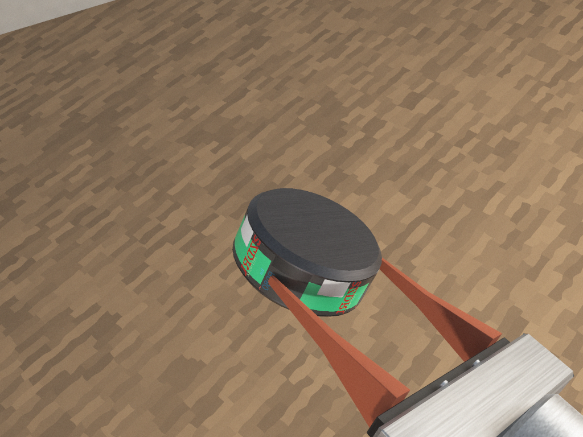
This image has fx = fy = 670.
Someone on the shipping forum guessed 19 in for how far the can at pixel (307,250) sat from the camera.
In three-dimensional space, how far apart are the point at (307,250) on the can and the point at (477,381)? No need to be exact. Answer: 4 in
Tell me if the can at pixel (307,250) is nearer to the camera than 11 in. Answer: no
